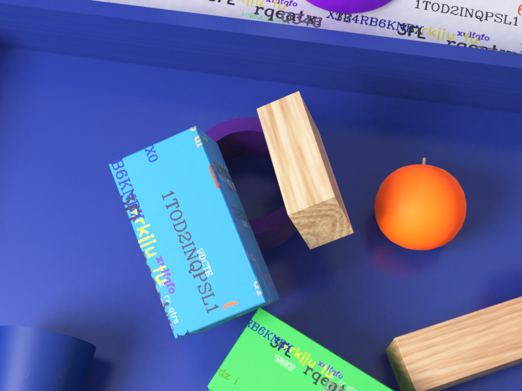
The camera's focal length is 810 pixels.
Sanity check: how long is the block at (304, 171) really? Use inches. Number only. 4.4
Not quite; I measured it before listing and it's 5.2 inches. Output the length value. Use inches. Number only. 5.2
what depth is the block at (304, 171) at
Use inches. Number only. 26.1
